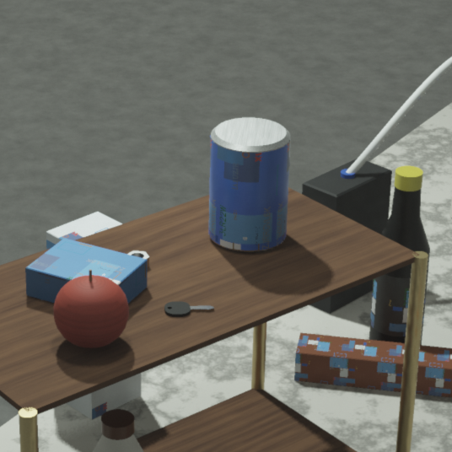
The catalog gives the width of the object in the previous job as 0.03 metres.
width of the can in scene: 0.07 metres
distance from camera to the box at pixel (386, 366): 1.74 metres
